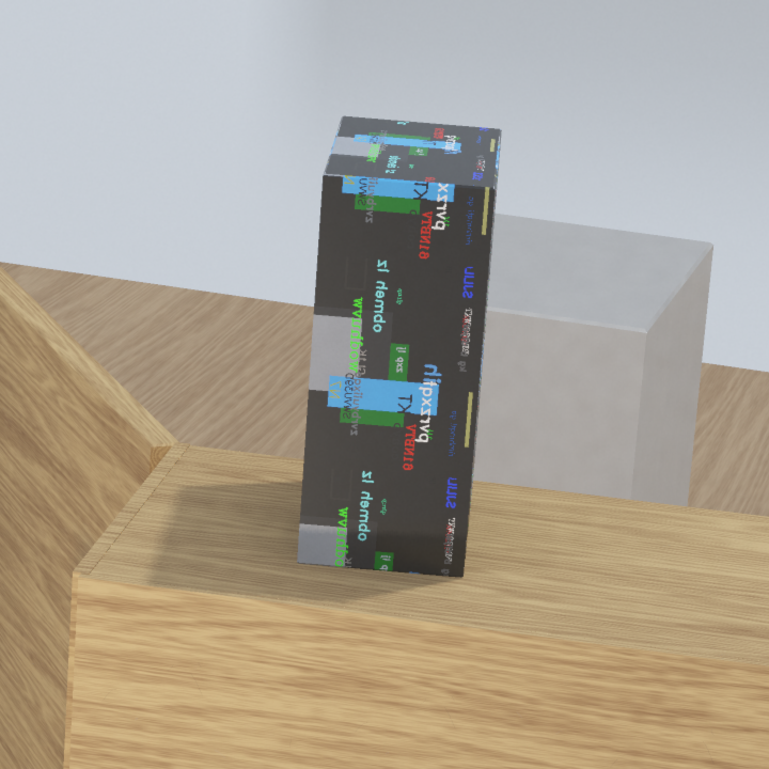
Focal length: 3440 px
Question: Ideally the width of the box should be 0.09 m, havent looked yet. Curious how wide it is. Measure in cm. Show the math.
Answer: Distance: about 129.3 cm
Endpoints: (312, 339), (483, 353)
Size in the image = sqrt((483 - 312)^2 + (353 - 339)^2) = 172 px
Actual size = distance * size in the image / focal length = 129.3 * 172 / 3440 = 6.5 cm
